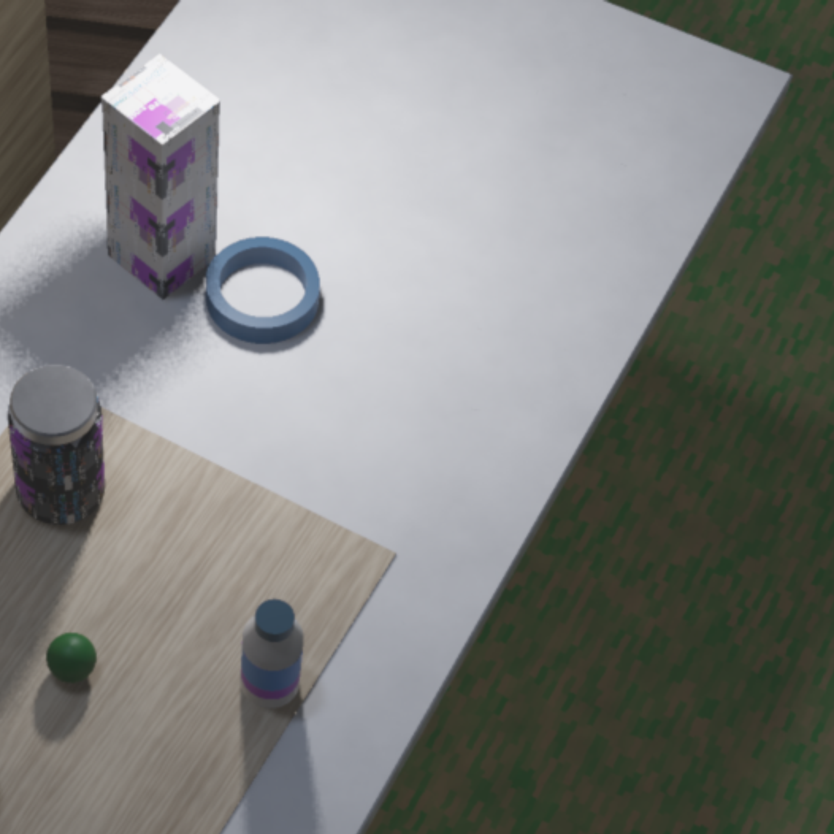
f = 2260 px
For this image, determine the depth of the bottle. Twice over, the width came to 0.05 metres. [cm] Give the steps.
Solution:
Real size ≈ 5.0 cm, as given
Opposite edges: (241, 651), (301, 656)
Size in pixels = √((301 - 241)² + (656 - 651)²) = 60 px
Distance = focal length × real size / size in pixels = 2260 × 5.0 / 60 = 188.3 cm
